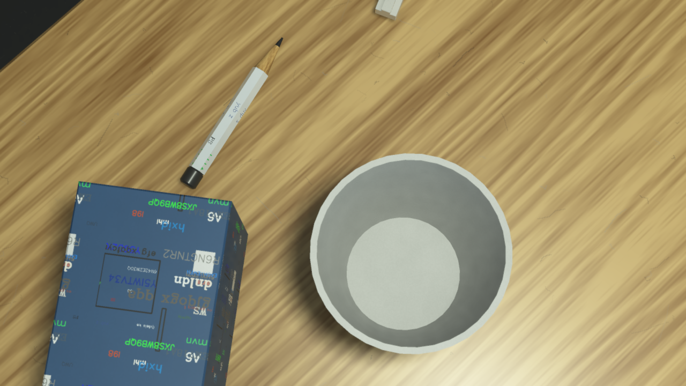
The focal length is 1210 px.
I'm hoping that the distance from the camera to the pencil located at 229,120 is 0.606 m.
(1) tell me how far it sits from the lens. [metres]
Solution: Around 0.623 m
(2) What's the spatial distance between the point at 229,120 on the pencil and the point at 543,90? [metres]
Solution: Around 0.166 m
